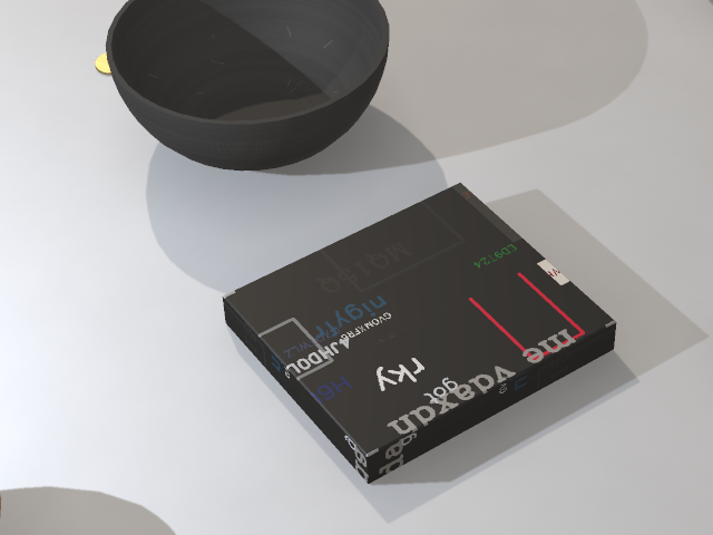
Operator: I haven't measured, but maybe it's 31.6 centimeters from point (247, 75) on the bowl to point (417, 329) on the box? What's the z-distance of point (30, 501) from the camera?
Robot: Point (30, 501) sits 81.2 centimeters from the camera.
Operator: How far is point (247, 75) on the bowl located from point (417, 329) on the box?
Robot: The 3D distance between point (247, 75) on the bowl and point (417, 329) on the box comes to 24.2 centimeters.
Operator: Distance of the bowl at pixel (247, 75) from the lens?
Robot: Along the camera's viewing axis, the bowl at pixel (247, 75) is 102.8 centimeters out.
